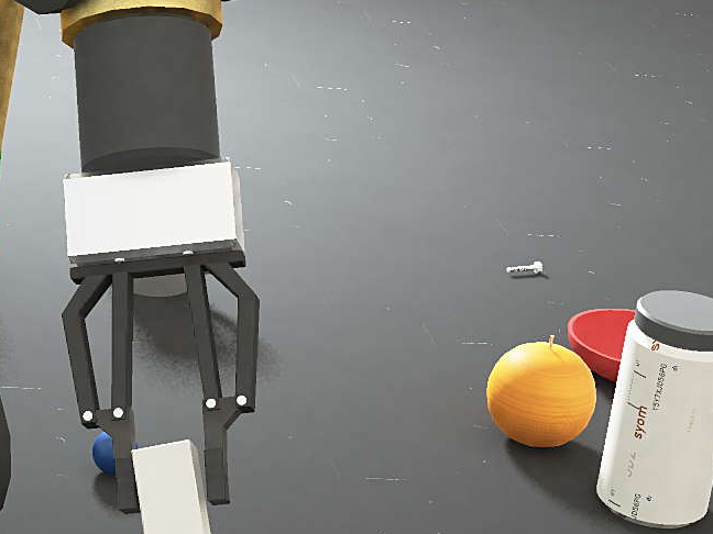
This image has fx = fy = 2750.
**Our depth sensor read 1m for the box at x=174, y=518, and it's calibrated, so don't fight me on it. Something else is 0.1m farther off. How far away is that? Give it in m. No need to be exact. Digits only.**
1.1

